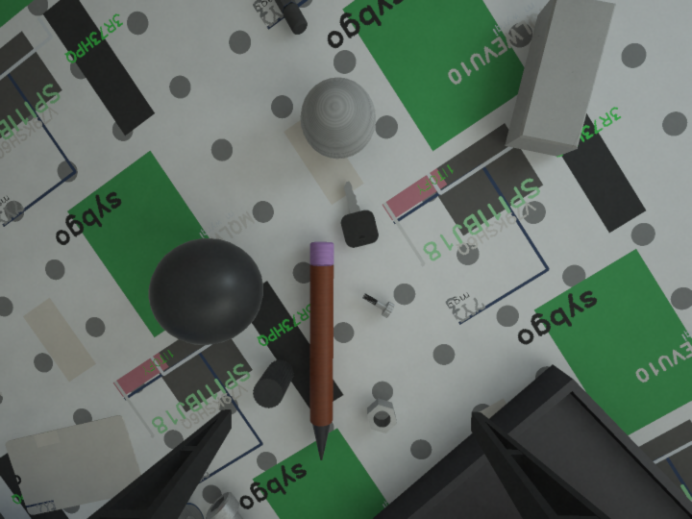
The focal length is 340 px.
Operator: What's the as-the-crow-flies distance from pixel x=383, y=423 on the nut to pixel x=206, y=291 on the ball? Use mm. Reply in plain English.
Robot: A straight line from pixel x=383, y=423 on the nut to pixel x=206, y=291 on the ball would be 134 mm long.
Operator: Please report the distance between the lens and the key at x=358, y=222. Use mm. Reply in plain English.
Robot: The depth of the key at x=358, y=222 is 203 mm.
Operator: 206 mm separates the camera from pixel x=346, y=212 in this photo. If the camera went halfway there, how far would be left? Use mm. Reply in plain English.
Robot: It works out to 103 mm.
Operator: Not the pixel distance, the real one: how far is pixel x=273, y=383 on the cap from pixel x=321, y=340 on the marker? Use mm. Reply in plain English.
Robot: Measured in 3D, the distance from pixel x=273, y=383 on the cap to pixel x=321, y=340 on the marker is 35 mm.
